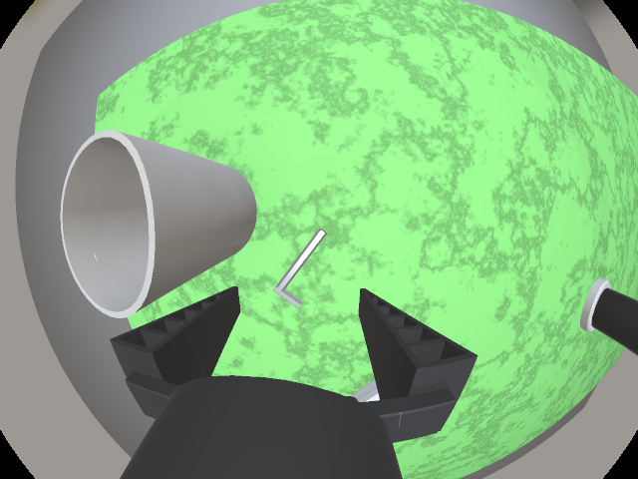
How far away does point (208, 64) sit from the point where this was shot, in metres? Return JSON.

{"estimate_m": 0.155}

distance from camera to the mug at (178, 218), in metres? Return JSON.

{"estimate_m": 0.075}

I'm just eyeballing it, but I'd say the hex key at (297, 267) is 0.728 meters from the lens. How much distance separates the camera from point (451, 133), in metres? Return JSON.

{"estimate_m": 0.157}

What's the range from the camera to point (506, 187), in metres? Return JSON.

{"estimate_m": 0.16}

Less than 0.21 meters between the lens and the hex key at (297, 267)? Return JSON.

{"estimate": true}

